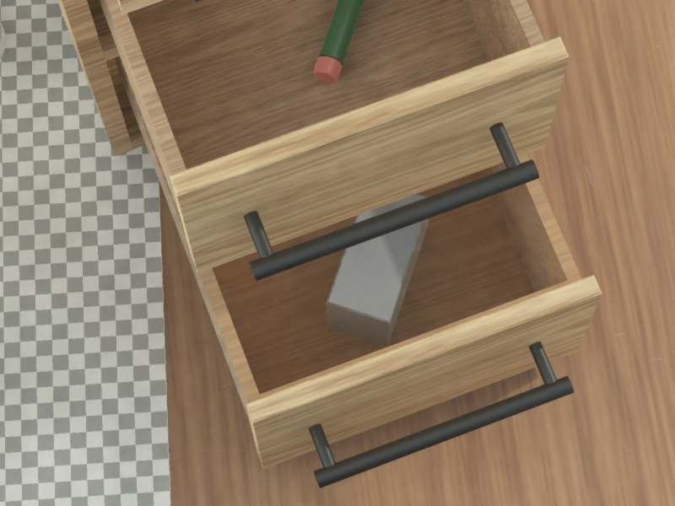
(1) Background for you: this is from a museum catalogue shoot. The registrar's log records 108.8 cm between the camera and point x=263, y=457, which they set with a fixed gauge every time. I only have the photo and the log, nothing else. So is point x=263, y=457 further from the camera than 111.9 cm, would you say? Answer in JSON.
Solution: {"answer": false}
